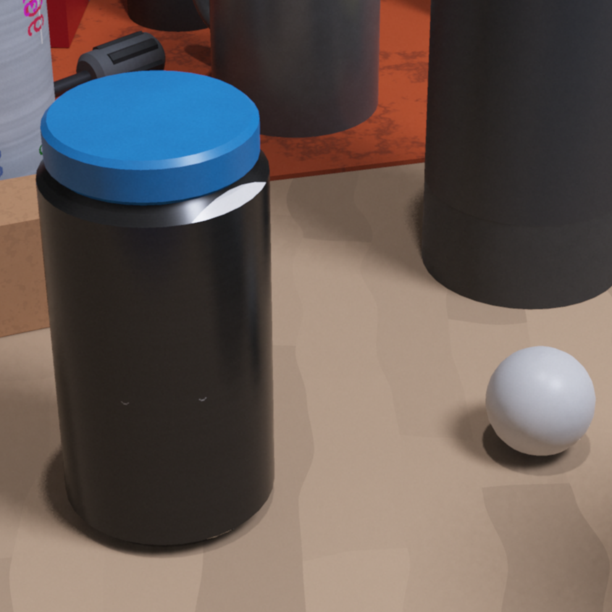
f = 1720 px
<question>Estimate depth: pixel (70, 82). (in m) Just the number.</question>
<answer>0.868</answer>
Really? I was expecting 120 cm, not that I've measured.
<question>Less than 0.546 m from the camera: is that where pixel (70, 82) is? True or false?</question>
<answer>False.</answer>
